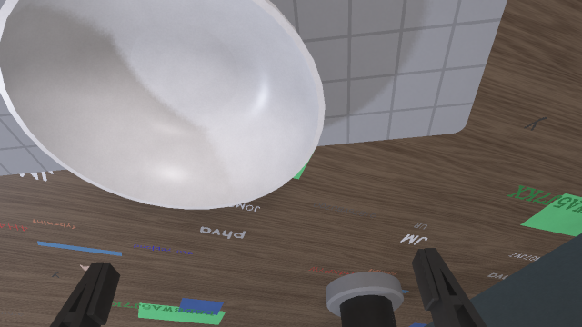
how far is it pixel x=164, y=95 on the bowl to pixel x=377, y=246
253 mm

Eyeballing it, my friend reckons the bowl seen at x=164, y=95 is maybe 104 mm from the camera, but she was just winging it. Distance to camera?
219 mm

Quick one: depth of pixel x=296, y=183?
289 mm

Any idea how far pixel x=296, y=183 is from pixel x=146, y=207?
130 mm

